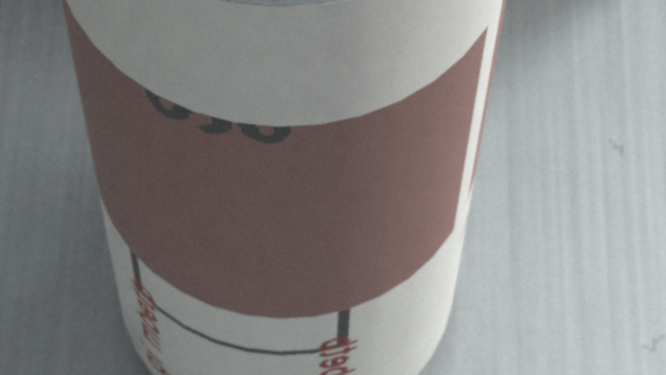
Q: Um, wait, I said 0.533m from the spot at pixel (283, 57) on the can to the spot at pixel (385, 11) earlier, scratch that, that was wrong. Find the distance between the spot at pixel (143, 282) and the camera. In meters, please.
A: Around 0.275m.
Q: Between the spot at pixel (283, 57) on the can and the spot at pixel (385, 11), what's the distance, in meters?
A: Around 0.012m.
